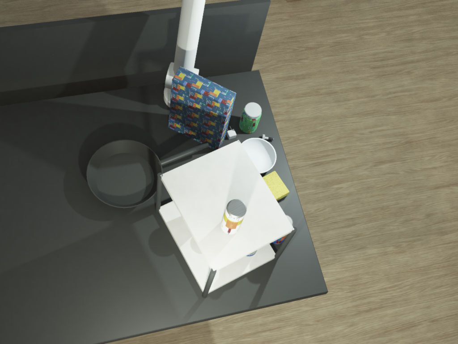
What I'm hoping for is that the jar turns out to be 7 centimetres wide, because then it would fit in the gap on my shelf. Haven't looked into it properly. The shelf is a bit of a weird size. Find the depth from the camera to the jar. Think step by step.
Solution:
Physical size ≈ 6.0 cm
Edges: (242, 114), (259, 120)
Apparent size = √((259 − 242)² + (120 − 114)²) = 18 px
Focal length ≈ 630 px
Distance from the camera = focal length × physical size ÷ apparent size = 630 × 6.0 ÷ 18 = 210.0 cm
